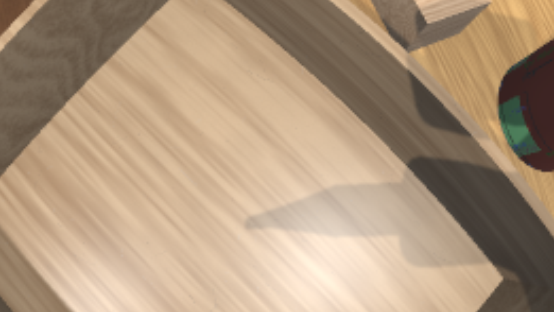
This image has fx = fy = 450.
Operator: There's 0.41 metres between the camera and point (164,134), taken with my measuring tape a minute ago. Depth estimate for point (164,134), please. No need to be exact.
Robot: 0.41 metres
